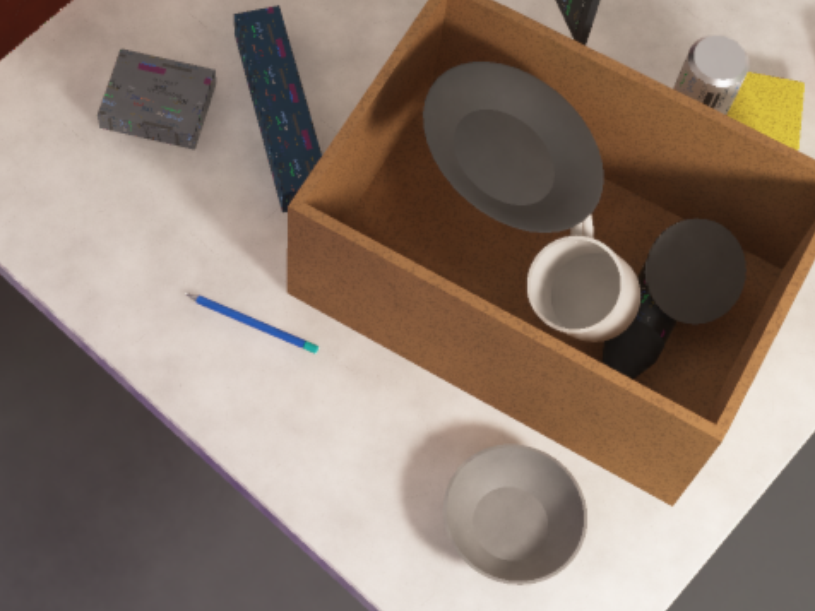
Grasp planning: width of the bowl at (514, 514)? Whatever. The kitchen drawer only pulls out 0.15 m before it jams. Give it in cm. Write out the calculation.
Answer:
Distance from the camera: about 134.7 cm
Endpoints: (444, 514), (586, 514)
Span in the image = 586 - 444 = 142 px
Focal length: about 1640 px
Real span = distance from the camera * span in the image / focal length = 134.7 * 142 / 1640 = 11.7 cm
